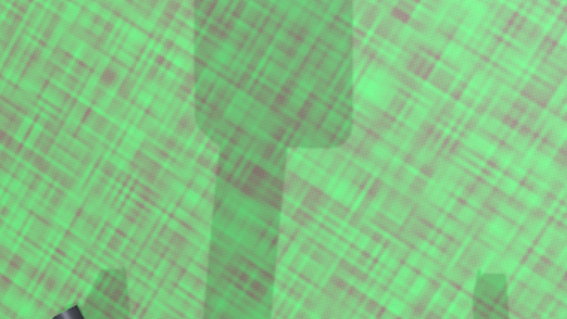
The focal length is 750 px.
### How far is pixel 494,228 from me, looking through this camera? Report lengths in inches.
Pixel 494,228 sits 6.5 in from the camera.

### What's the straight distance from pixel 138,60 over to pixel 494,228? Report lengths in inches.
Straight-line distance, pixel 138,60 to pixel 494,228: 3.6 in.

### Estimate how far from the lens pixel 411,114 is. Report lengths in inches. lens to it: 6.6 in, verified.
In camera coordinates, pixel 411,114 has a depth of 6.6 in.

